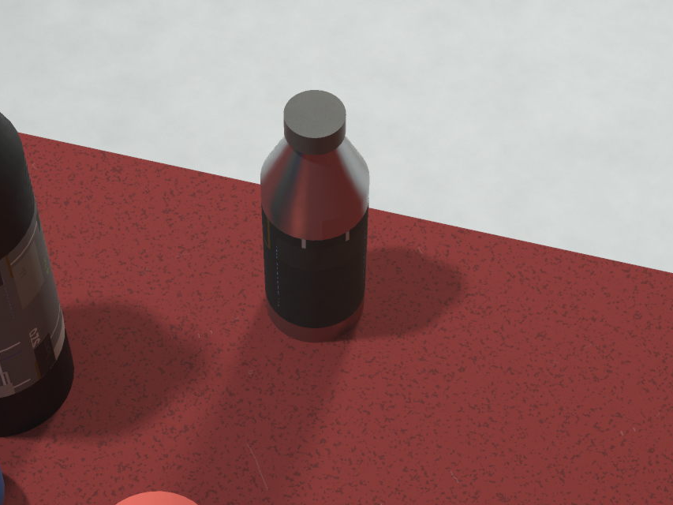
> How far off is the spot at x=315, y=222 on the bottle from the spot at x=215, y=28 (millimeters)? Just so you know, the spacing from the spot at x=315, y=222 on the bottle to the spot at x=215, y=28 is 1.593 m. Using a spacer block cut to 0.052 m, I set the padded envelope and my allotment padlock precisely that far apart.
1593 millimetres.
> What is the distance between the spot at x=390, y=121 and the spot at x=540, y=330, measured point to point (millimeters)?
1334 millimetres.
